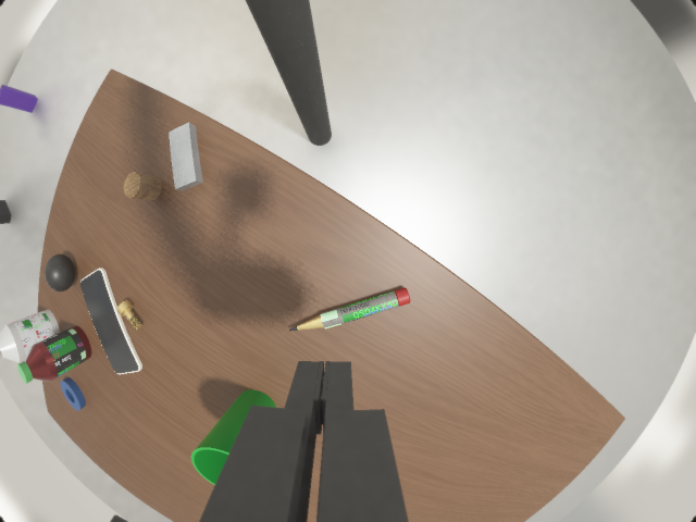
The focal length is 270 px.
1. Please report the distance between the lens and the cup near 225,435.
7.4 in
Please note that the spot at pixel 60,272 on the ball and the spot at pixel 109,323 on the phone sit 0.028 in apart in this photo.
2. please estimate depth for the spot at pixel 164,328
10.7 in
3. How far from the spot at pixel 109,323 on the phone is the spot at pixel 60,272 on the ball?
That 0.028 in doesn't fit this picture. I'd estimate 4.3 in.
